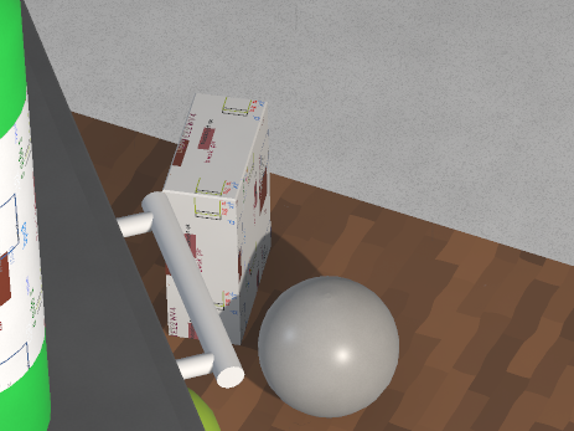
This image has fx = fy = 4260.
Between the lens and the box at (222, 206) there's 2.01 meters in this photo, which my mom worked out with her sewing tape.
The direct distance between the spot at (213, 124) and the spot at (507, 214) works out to 1.2 meters.
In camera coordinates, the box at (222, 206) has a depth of 2.01 meters.
